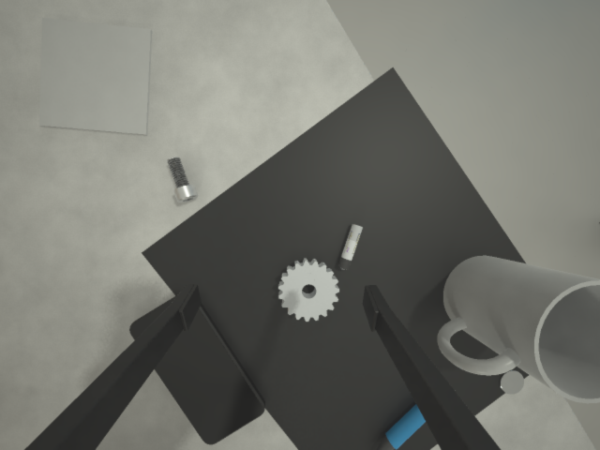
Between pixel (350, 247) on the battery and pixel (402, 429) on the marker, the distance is 19 centimeters.
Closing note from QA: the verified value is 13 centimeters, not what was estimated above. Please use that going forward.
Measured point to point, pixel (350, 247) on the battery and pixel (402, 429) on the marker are 13 centimeters apart.
